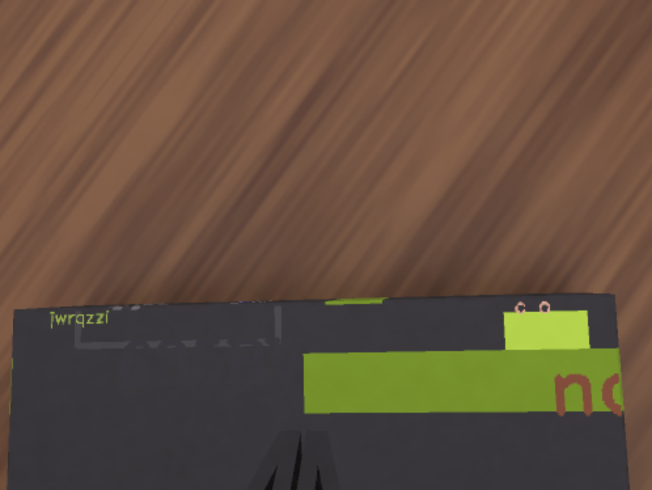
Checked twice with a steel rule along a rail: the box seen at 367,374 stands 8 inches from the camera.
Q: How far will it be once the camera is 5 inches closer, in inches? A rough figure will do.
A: 3 inches
